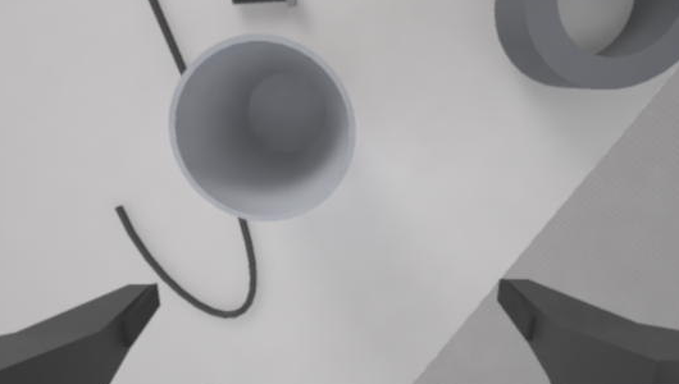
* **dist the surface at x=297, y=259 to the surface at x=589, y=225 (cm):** 92
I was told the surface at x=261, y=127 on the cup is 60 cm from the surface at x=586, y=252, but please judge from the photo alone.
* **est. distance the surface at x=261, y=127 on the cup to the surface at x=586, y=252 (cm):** 99
